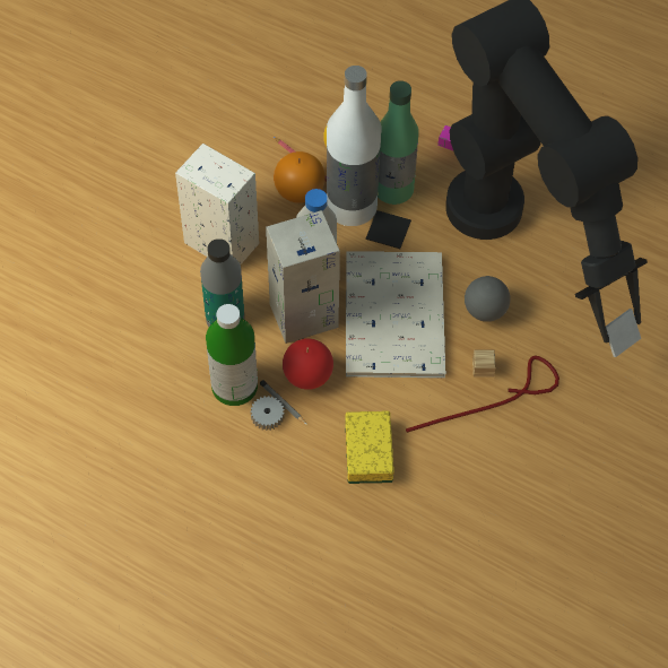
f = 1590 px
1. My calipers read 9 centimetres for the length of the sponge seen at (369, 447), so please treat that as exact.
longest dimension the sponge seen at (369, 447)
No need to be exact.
9 centimetres.
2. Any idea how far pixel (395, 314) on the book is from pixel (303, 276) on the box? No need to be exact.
18 centimetres.
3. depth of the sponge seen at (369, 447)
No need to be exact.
196 centimetres.
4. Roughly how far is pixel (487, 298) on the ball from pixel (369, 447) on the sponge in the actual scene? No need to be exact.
25 centimetres.
